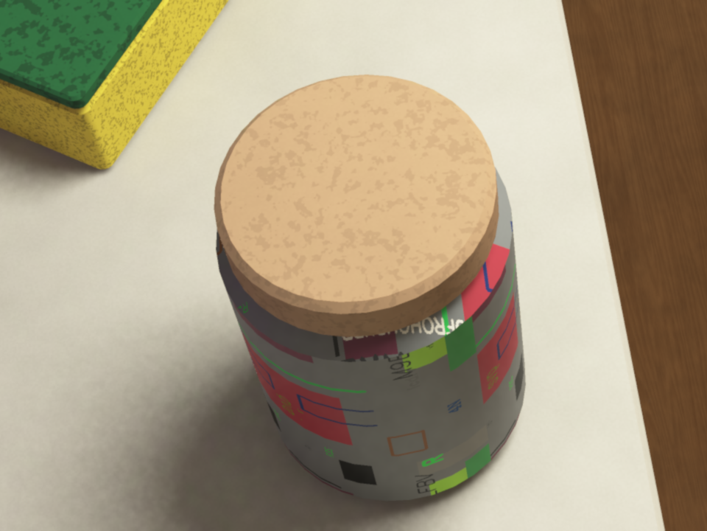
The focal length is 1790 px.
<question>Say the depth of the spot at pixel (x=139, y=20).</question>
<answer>549 millimetres</answer>
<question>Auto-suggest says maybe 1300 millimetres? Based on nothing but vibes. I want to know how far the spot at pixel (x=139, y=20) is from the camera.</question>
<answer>549 millimetres</answer>
